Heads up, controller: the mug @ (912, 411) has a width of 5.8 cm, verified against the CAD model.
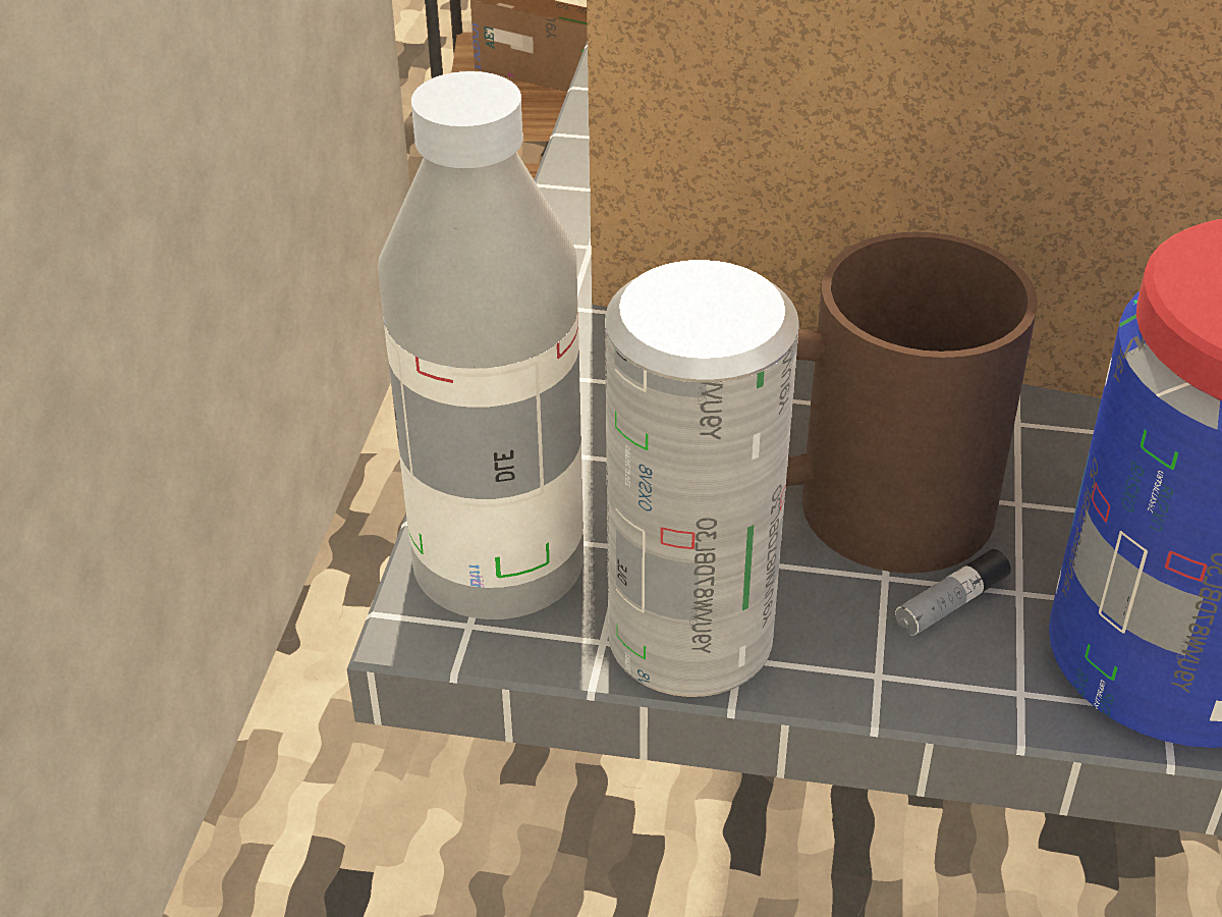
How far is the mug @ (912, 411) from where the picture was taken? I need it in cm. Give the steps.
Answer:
Physical size ≈ 5.8 cm (your figure)
Endpoints: (813, 382), (1013, 421)
Size in pixels = √((1013 - 813)² + (421 - 382)²) = 204 px
Focal length ≈ 1700 px
Distance = focal length × physical size / size in pixels = 1700 × 5.8 / 204 = 48.3 cm
